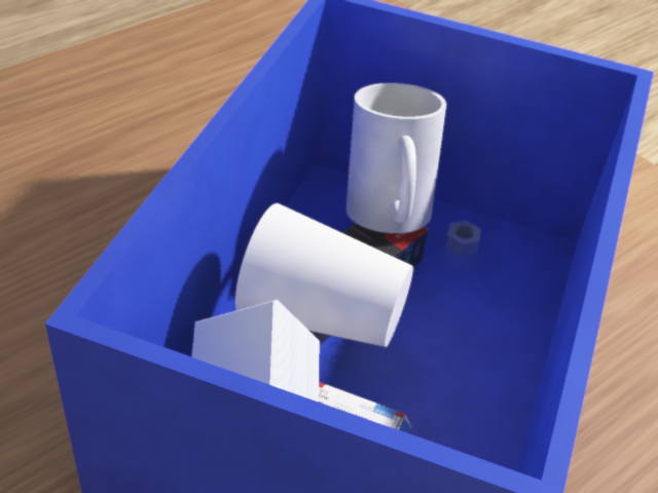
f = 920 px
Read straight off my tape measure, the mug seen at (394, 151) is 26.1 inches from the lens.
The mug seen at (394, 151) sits 26.1 inches from the camera.
